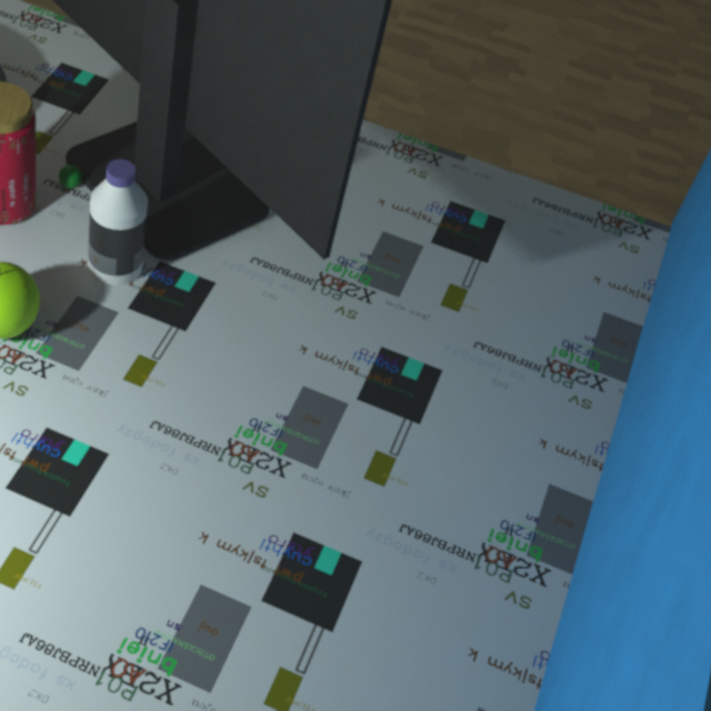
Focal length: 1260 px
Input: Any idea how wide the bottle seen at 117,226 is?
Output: Approx. 0.06 metres.
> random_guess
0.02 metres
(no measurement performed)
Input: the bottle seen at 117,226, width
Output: Approx. 0.06 metres.
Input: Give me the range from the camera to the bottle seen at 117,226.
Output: Approx. 1.34 metres.
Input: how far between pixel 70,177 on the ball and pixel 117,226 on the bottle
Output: Approx. 0.17 metres.
